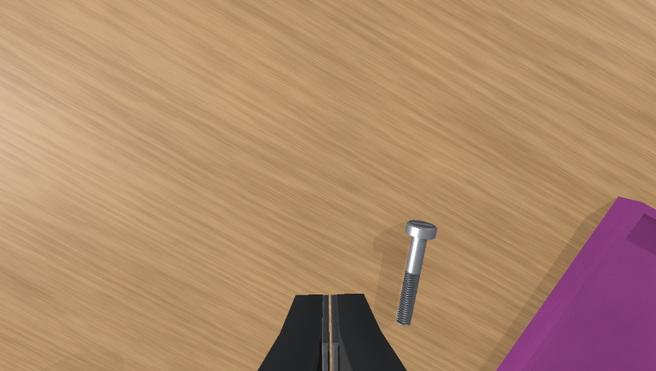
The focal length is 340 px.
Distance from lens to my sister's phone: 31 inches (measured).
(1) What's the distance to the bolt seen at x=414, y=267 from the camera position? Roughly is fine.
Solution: Roughly 7 inches.
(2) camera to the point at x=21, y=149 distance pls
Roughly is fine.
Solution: It's 7 inches away.
